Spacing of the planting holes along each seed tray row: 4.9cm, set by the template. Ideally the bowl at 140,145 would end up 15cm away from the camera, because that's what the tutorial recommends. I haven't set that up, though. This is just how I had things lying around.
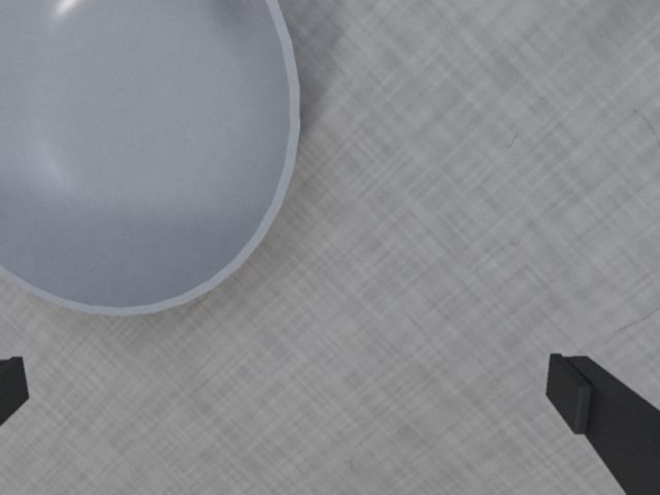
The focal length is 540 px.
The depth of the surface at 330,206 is 20.5cm.
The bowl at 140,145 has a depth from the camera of 20.9cm.
